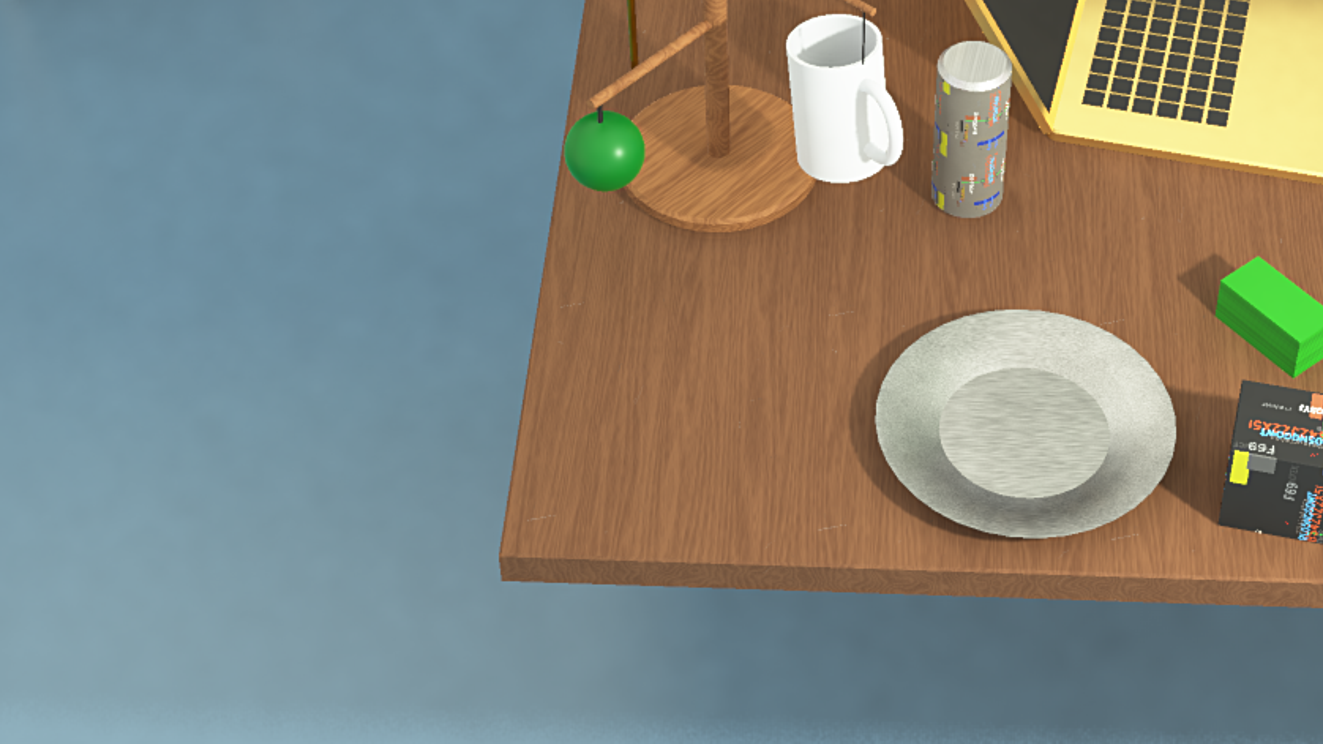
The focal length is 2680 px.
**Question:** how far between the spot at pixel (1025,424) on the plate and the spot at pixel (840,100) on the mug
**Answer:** 0.25 m

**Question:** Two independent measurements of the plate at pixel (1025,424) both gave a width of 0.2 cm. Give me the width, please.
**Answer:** About 0.2 m, going by the photo. Is 0.2 cm a typo?

